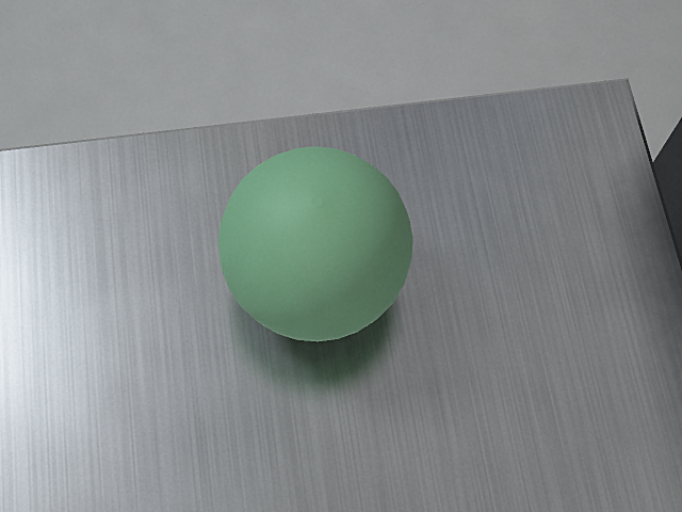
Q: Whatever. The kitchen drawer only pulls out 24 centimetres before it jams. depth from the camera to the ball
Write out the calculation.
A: Actual size ≈ 5.5 cm
Edge pixels: (246, 175), (384, 312)
Apparent size = √((384 − 246)² + (312 − 175)²) = 194 px
Focal length ≈ 1060 px
Depth = focal length × actual size / apparent size = 1060 × 5.5 / 194 = 30.1 cm
